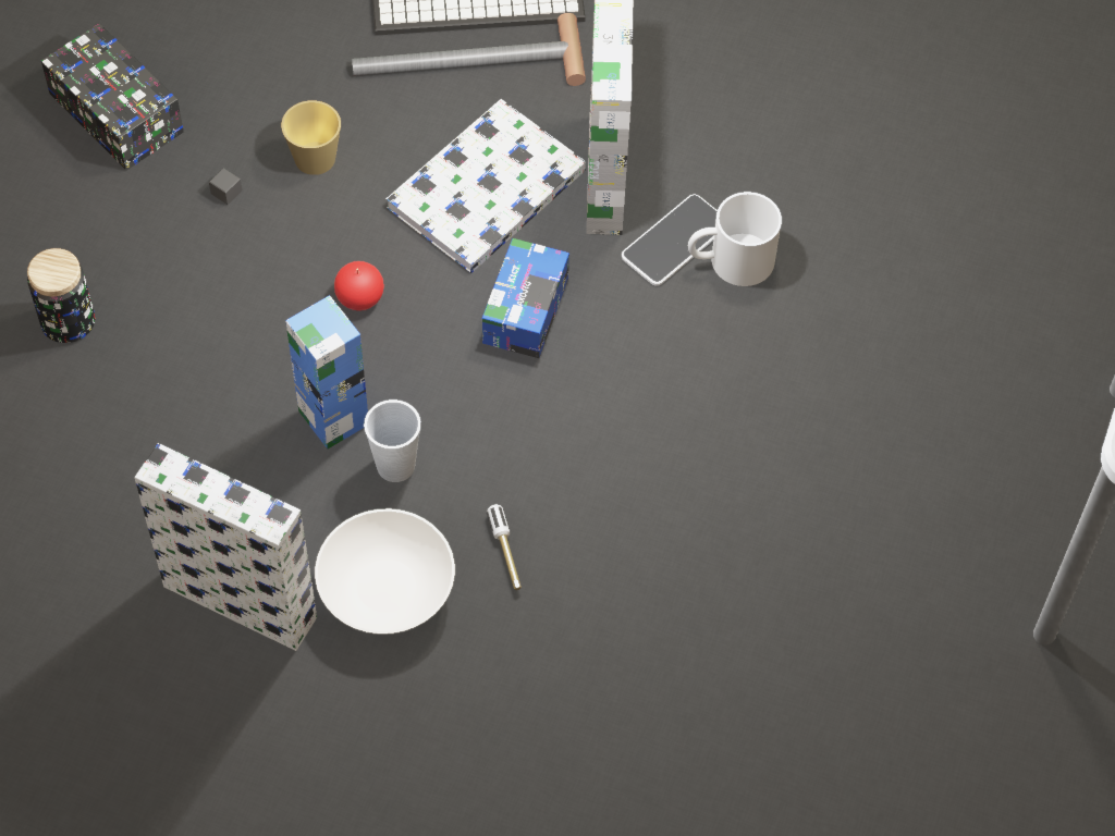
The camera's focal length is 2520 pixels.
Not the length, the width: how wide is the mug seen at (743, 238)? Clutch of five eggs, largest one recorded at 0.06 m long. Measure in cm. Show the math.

Depth ~ 336.2 cm
Edges: (716, 271), (776, 205)
Size in pixels = sqrt((776 - 716)**2 + (271 - 205)**2) = 89 px
Actual size = depth * size in pixels / focal length = 336.2 * 89 / 2520 = 11.9 cm
